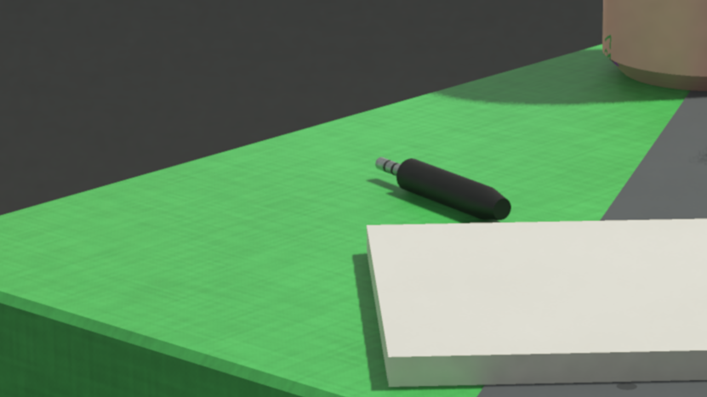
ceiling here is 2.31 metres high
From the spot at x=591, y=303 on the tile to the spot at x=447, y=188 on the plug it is 0.102 metres.
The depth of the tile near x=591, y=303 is 0.64 metres.
